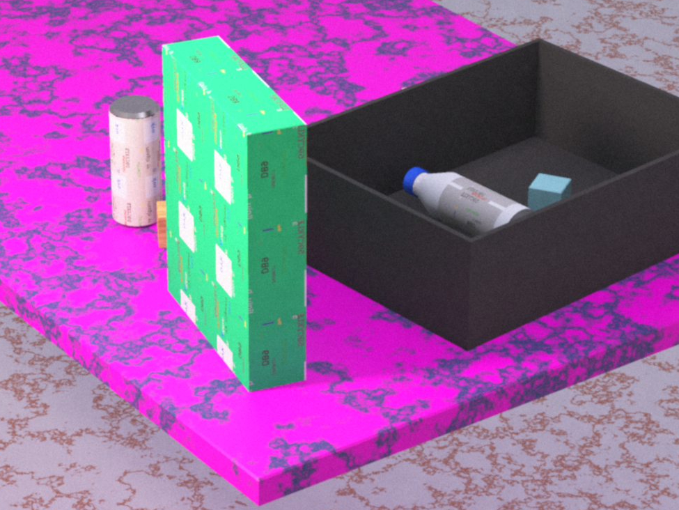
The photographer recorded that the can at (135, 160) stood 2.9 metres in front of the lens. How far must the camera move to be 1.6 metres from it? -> Going by the figure you gave, it's 1.3 metres.
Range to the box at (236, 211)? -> The depth is 2.58 metres.
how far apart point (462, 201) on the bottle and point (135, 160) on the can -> I get 0.35 metres.
